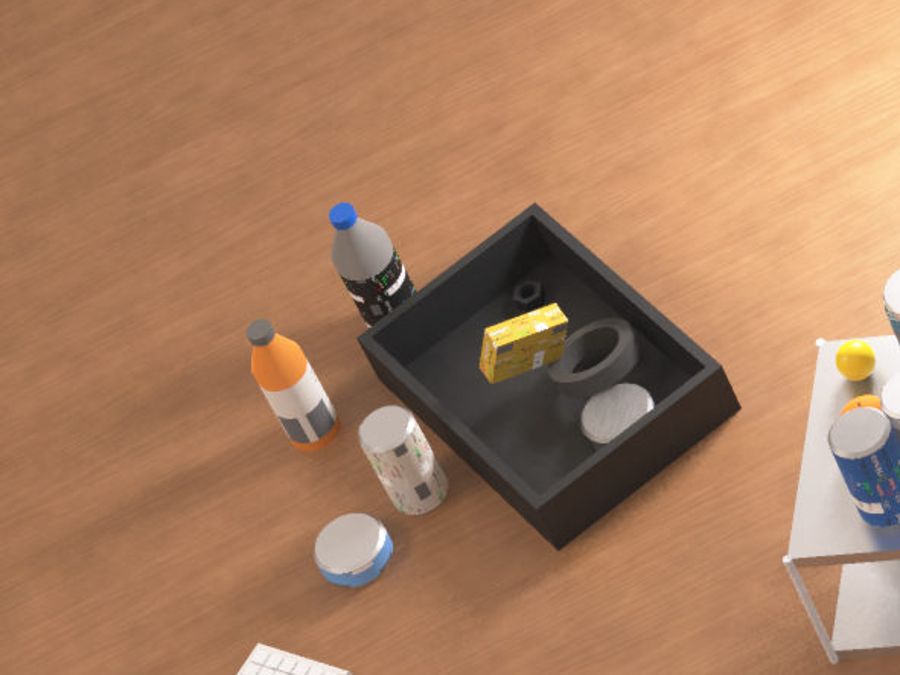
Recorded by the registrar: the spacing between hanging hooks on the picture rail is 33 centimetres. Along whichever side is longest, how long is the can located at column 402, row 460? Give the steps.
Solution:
Distance: about 552.4 cm
Opposite edges: (375, 410), (431, 510)
Span in pixels = sqrt((431 - 375)^2 + (510 - 410)^2) = 115 px
Focal length: about 4990 px
Real span = distance * span in pixels / focal length = 552.4 * 115 / 4990 = 12.7 cm
